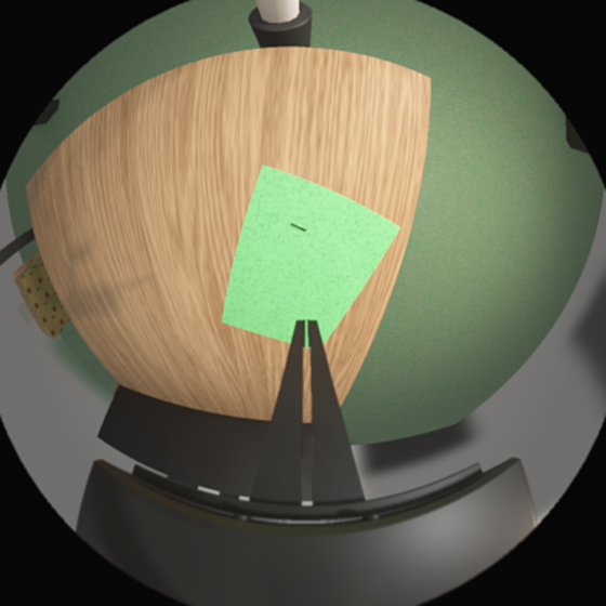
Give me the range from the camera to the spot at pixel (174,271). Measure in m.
0.331
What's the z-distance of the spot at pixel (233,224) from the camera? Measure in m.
0.284
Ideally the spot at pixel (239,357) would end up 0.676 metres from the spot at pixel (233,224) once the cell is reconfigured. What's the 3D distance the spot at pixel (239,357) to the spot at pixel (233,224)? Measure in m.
0.333
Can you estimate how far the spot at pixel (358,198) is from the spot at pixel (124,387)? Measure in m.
1.325
